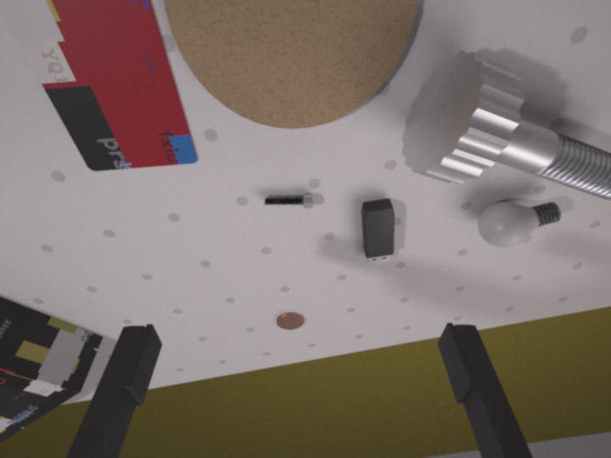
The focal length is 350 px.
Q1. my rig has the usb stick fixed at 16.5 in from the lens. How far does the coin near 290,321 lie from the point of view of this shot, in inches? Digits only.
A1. 10.6

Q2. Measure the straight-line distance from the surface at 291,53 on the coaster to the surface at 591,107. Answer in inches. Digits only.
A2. 5.7

